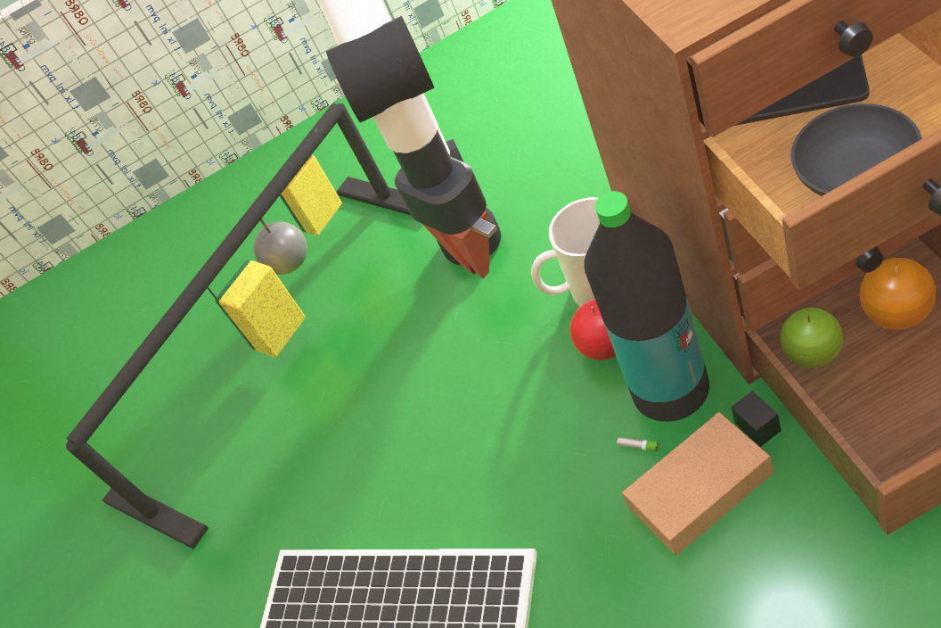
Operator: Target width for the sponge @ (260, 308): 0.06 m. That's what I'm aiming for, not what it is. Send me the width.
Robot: 0.08 m
